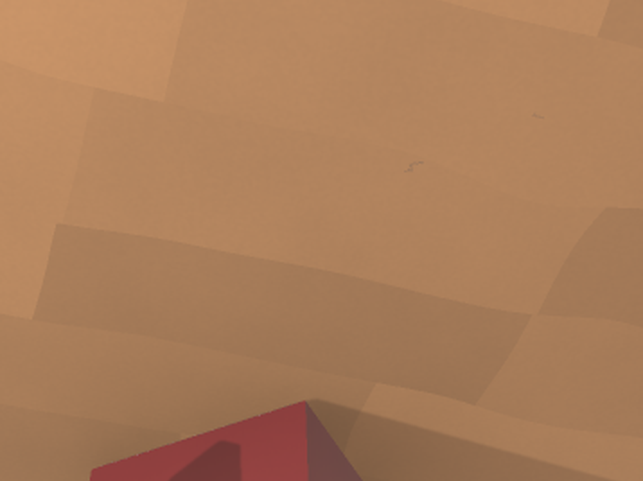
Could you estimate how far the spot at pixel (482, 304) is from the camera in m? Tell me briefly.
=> The depth is 0.153 m.
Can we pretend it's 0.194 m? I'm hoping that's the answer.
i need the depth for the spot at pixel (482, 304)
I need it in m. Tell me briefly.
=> Close to 0.153 m.
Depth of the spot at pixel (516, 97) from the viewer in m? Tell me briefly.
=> Around 0.128 m.
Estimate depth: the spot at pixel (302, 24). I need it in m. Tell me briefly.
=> I'd estimate 0.119 m.
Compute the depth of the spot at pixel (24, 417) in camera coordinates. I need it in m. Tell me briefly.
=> Roughly 0.166 m from the viewpoint.
